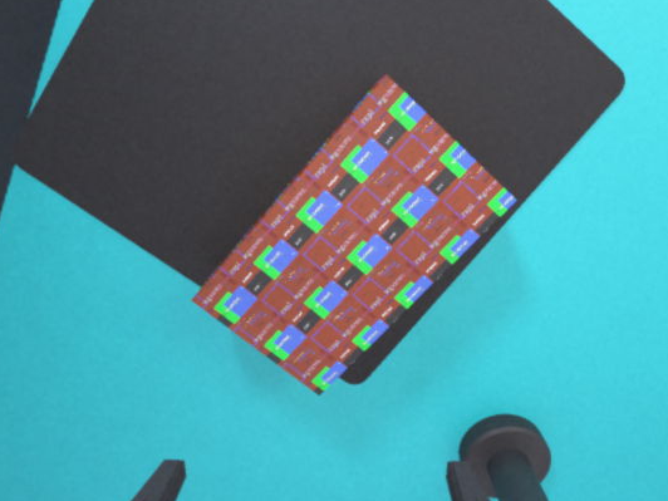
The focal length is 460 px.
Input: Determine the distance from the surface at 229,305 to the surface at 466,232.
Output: It comes to 7.5 inches.
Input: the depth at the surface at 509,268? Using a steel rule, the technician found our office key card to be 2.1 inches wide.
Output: Depth: 16.5 inches.
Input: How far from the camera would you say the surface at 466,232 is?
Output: Approximately 13.3 inches.
